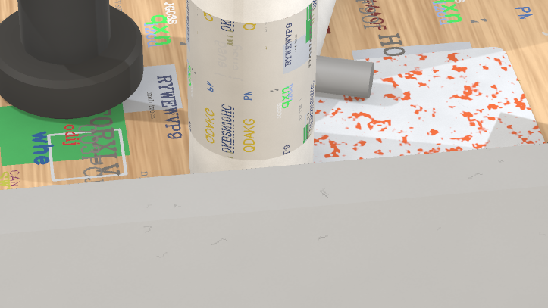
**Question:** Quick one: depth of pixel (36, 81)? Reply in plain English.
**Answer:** 148.6 cm, roughly.

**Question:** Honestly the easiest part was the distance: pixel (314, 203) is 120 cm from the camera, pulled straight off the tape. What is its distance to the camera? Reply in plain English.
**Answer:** That's 120 cm.

